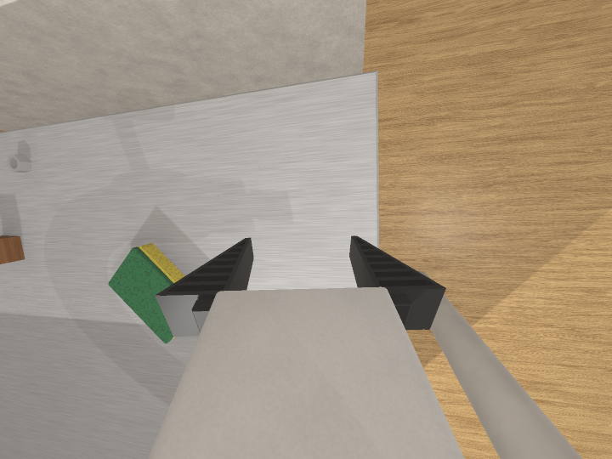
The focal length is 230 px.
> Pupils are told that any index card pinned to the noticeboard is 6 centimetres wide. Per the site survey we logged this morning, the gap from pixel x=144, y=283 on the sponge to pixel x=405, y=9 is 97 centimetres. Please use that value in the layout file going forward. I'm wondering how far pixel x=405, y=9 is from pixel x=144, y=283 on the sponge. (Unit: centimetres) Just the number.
97
